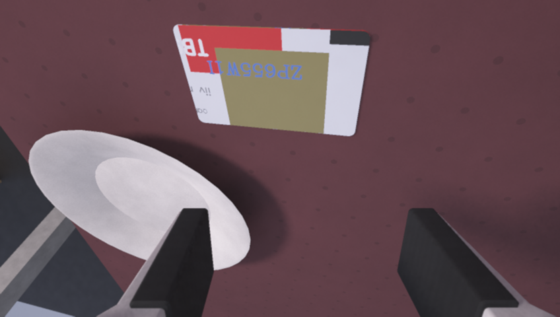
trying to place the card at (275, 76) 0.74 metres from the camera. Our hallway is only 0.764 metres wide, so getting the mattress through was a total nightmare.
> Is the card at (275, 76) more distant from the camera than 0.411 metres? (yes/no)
no
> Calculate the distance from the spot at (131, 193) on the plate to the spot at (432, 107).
0.215 metres
